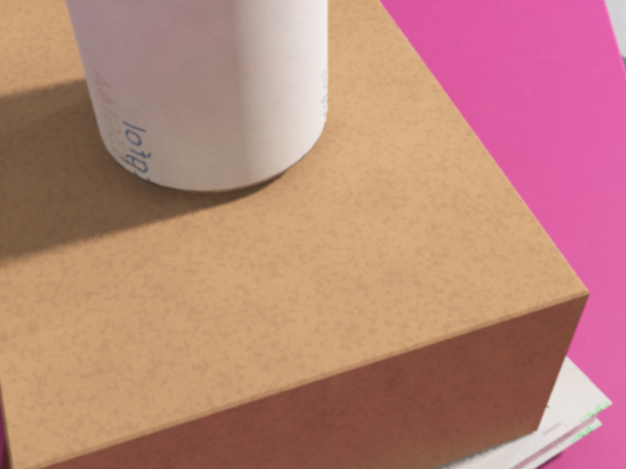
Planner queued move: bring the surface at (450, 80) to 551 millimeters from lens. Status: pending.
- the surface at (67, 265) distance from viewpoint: 222 millimeters
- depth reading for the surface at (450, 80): 422 millimeters
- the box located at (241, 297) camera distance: 215 millimeters
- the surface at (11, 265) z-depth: 223 millimeters
